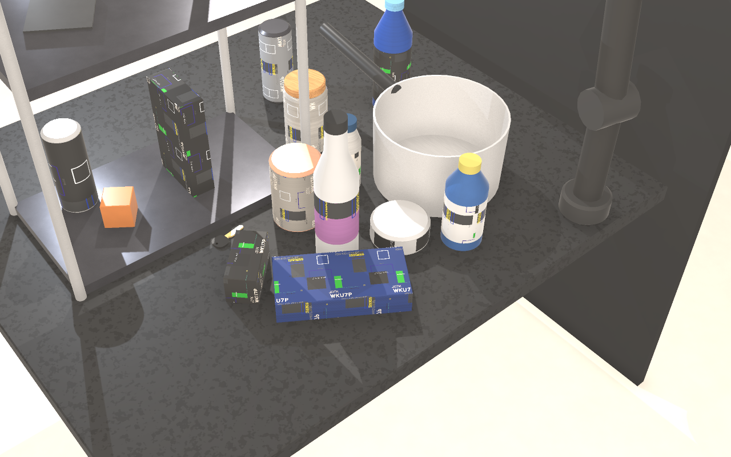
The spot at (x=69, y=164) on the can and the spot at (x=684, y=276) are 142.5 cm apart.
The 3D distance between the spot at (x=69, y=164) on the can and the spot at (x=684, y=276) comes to 142.5 cm.
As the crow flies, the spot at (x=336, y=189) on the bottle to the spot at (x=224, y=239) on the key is 21.4 cm.
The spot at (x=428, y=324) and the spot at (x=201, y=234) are 35.2 cm apart.
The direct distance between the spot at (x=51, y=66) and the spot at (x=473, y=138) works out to 67.3 cm.
